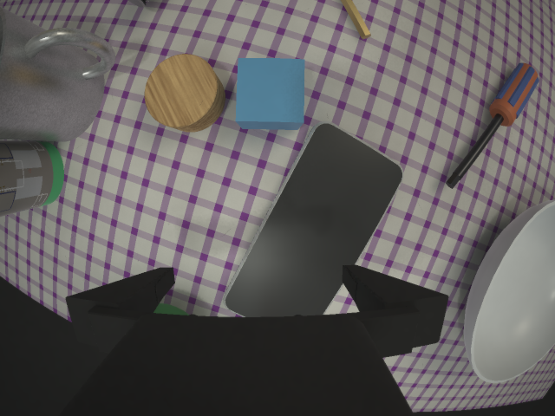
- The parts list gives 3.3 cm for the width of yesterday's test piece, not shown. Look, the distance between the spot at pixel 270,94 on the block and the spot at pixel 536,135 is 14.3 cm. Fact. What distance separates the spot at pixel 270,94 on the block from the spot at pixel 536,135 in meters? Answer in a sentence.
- That's given as 0.143 meters.
